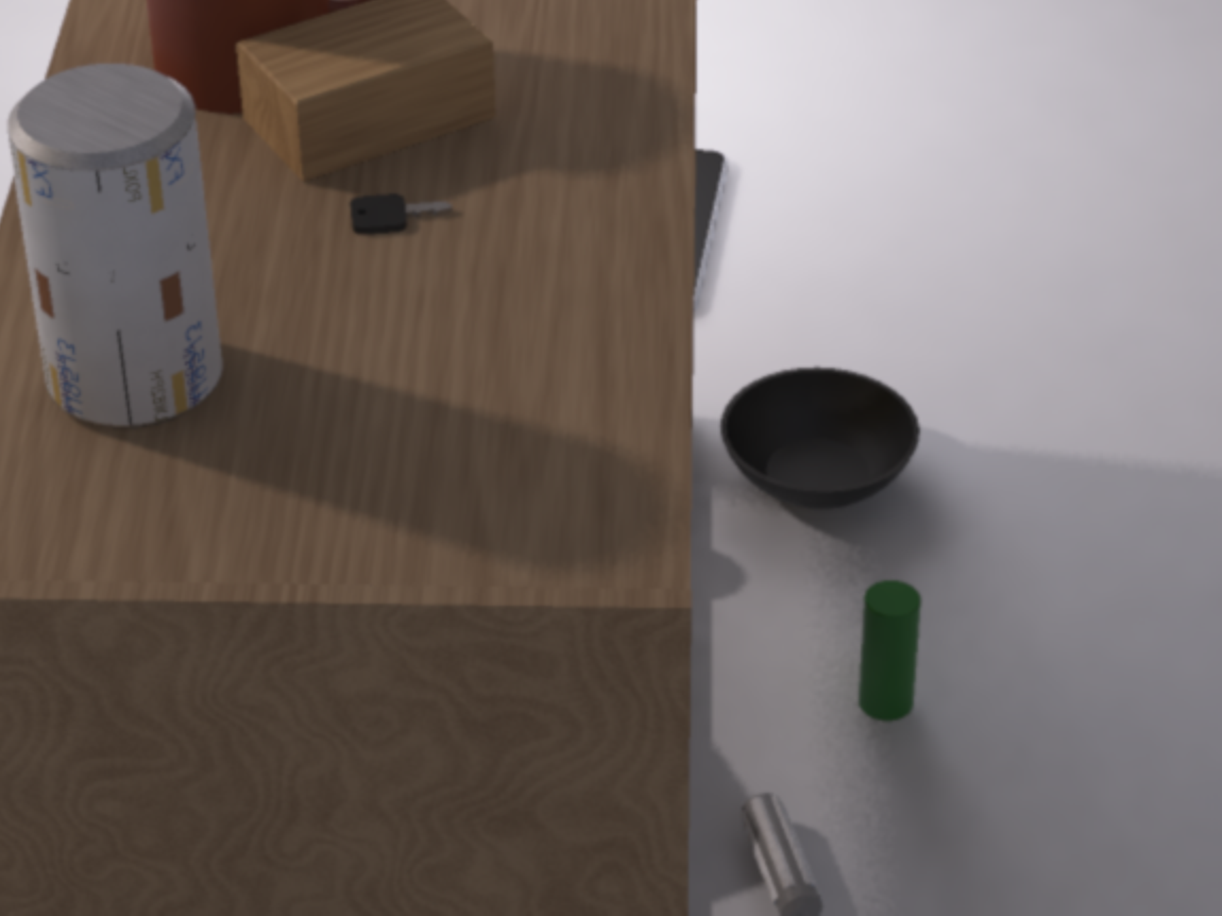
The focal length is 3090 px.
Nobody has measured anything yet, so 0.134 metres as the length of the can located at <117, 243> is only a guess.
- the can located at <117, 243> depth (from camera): 1.087 metres
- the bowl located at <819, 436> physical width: 0.099 metres
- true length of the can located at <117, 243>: 0.133 metres
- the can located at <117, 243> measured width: 0.065 metres
